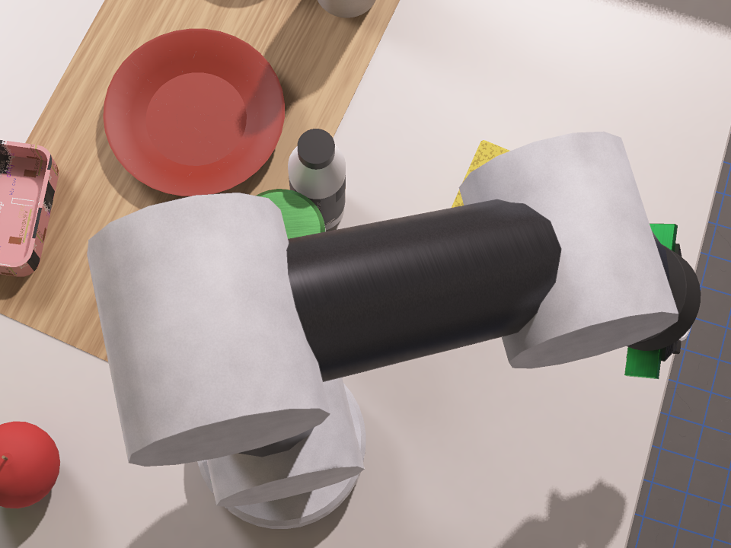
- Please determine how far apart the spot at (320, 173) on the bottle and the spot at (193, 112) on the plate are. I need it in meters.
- 0.197m
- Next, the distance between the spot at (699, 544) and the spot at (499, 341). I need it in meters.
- 1.024m
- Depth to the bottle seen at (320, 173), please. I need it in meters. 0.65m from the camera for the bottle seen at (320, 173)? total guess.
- 1.06m
